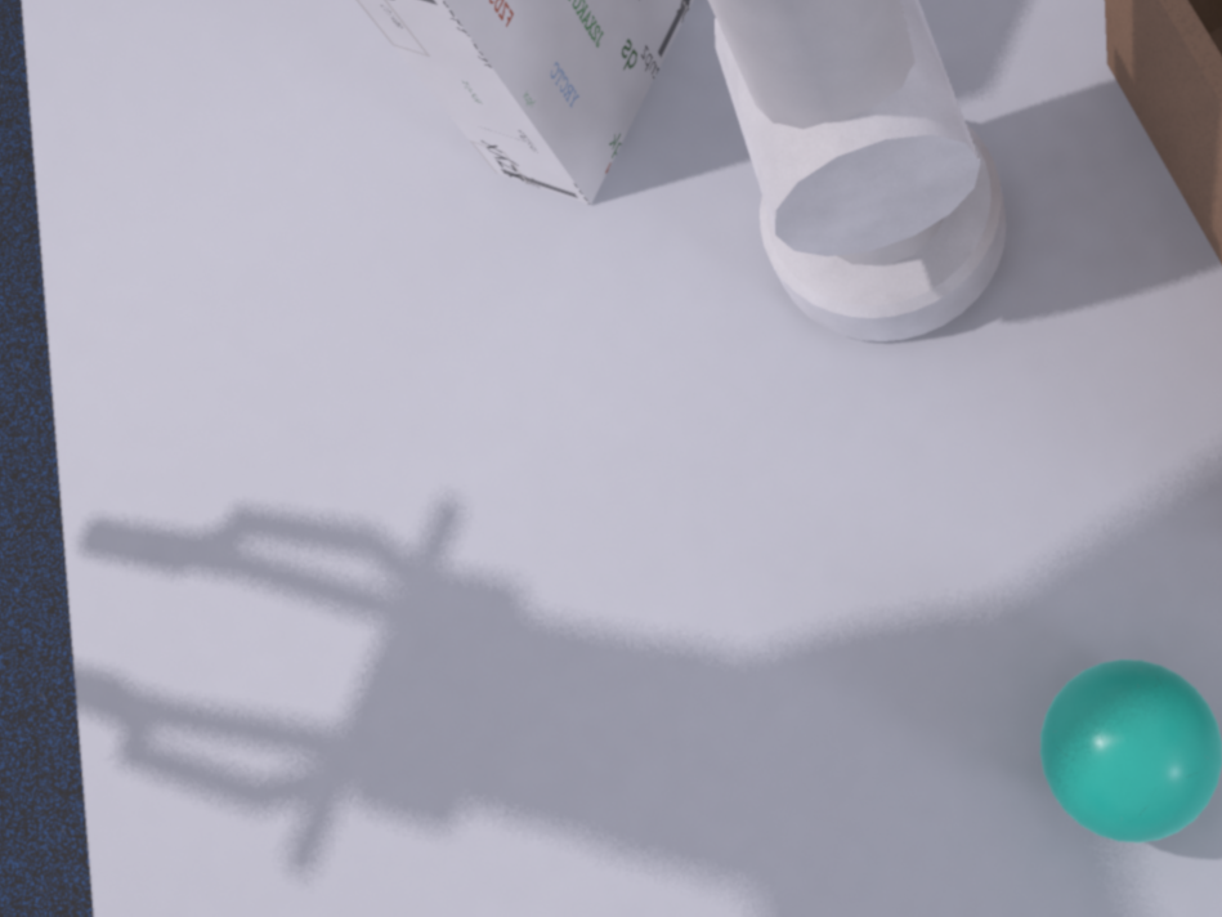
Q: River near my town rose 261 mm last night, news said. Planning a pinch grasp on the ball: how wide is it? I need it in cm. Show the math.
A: Depth ≈ 58.1 cm
Opposite edges: (1041, 750), (1221, 750)
Span in pixels = 1221 − 1041 = 180 px
Focal length ≈ 1600 px
Real span = depth × span in pixels / focal length = 58.1 × 180 / 1600 = 6.5 cm
